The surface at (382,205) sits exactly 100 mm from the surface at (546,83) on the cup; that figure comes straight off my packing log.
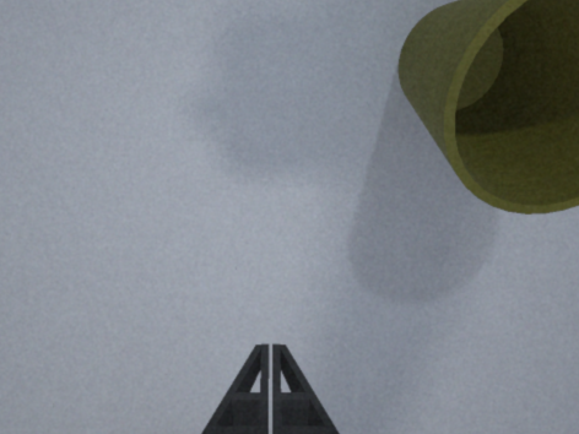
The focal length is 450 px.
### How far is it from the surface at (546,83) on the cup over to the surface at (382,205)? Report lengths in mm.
100

